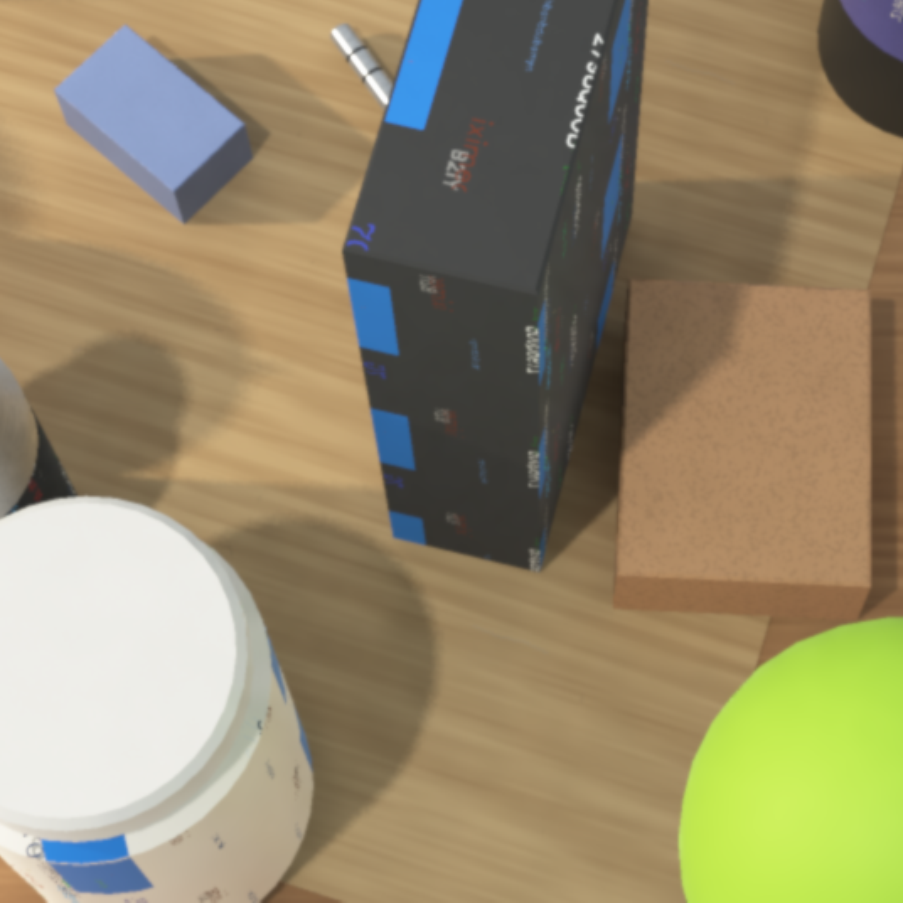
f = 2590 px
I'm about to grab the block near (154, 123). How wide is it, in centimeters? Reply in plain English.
Maybe 2.9 centimetres.
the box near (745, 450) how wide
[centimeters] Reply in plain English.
Around 5.9 centimetres, I'd say.
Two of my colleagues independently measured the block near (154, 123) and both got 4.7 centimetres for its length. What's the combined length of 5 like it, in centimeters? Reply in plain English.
Going by the figure you gave, it's 23.5 centimetres.
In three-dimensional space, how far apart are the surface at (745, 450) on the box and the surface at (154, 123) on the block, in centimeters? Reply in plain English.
It comes to 17.2 centimetres.
